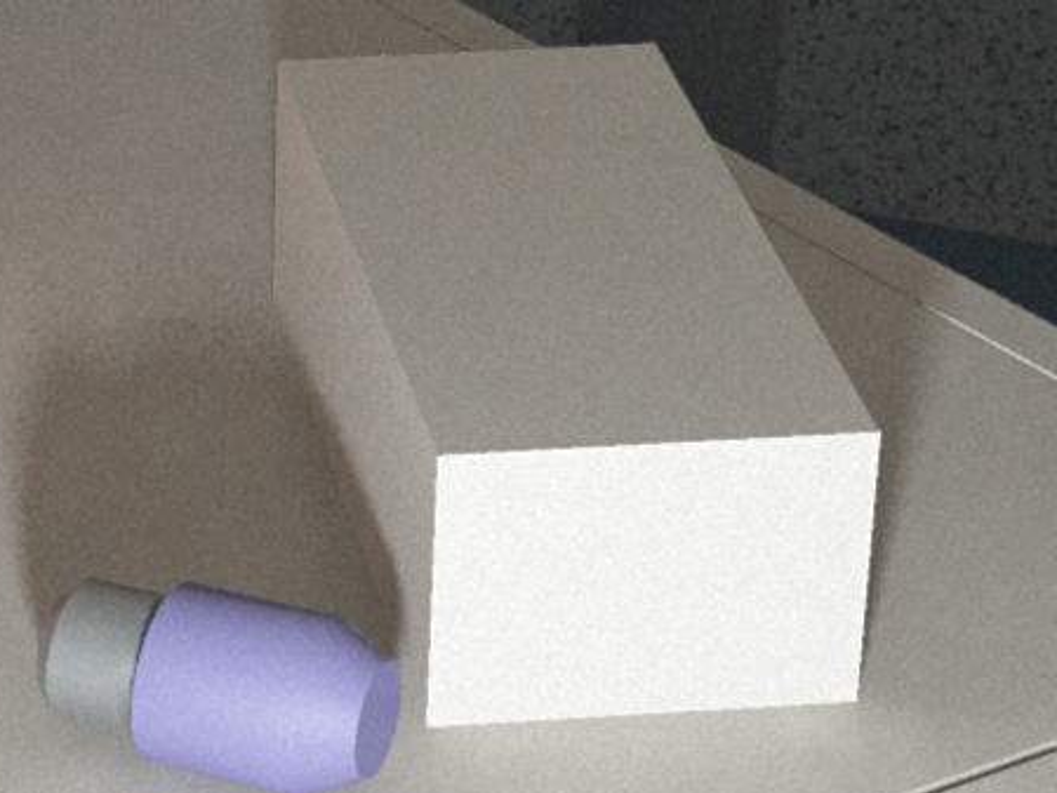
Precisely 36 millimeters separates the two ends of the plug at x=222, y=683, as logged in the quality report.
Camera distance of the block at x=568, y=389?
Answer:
~505 millimeters.
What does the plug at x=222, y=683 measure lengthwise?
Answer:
36 millimeters.
